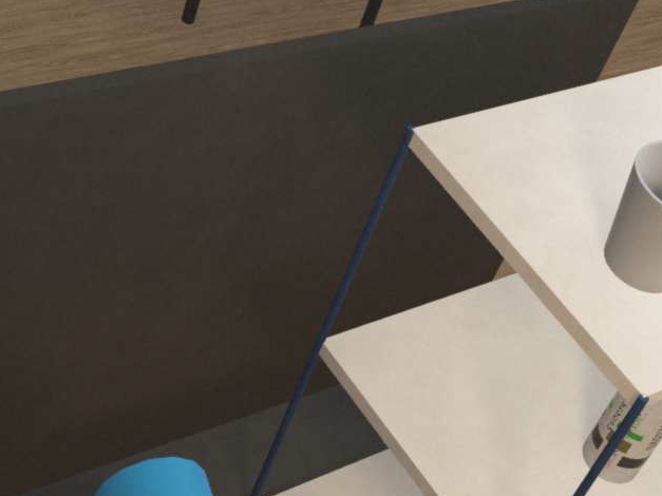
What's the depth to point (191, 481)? That's 1.189 m.
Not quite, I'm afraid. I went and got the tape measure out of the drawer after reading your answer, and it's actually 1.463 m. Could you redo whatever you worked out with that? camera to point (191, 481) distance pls Based on your figure, 1.463 m.
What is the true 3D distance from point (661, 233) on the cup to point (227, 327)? I get 1.04 m.
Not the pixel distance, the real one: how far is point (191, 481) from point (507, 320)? I get 0.575 m.
